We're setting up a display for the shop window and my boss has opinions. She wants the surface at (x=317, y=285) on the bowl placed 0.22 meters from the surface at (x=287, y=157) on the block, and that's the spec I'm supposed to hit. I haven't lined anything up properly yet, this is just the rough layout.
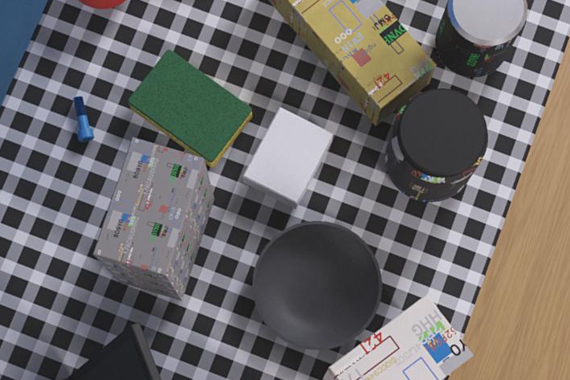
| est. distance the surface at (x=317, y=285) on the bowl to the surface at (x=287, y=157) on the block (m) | 0.126 |
